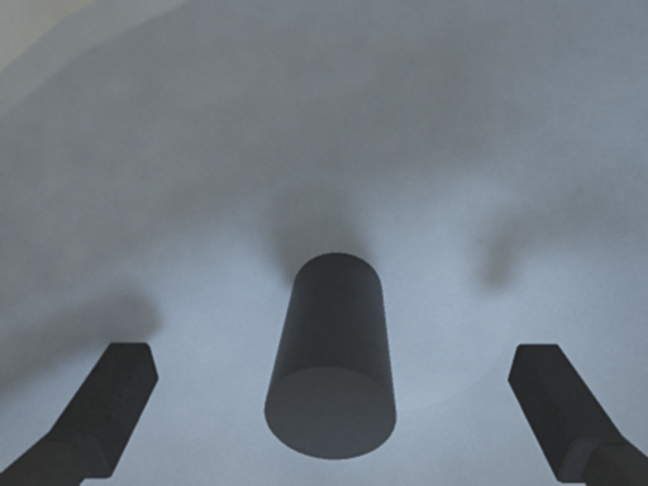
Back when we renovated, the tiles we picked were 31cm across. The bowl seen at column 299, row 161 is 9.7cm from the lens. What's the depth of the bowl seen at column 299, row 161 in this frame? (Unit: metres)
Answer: 0.097
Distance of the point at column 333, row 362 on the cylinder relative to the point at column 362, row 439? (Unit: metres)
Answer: 0.022
